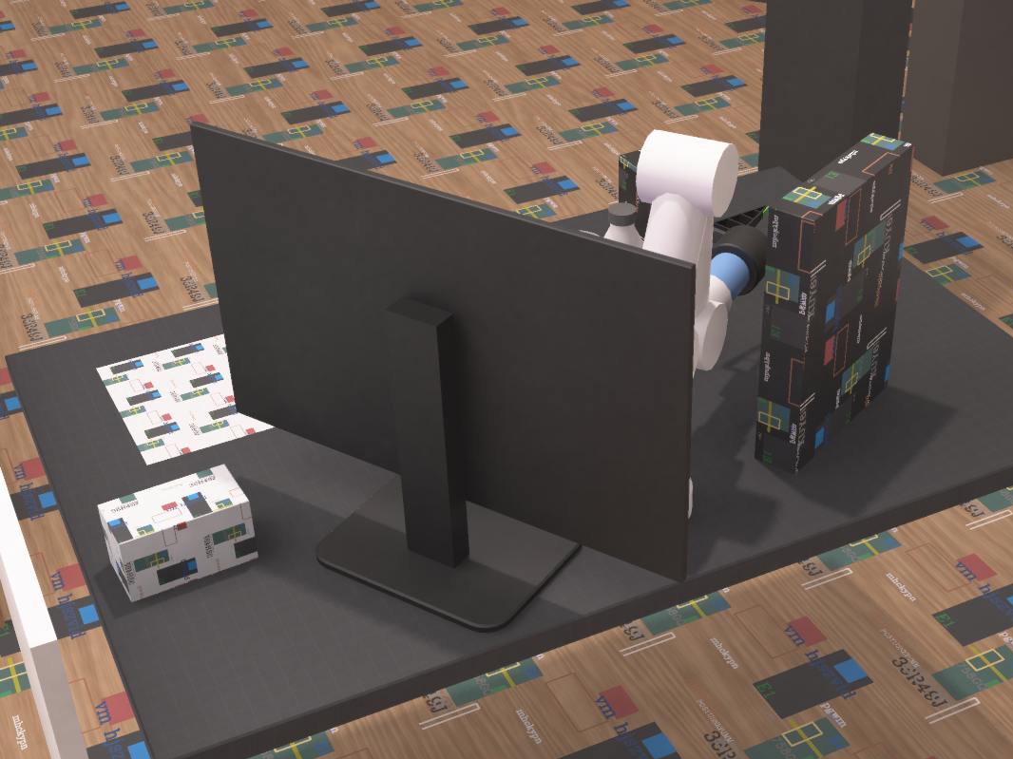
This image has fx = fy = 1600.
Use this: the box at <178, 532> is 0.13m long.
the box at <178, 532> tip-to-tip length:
0.13m
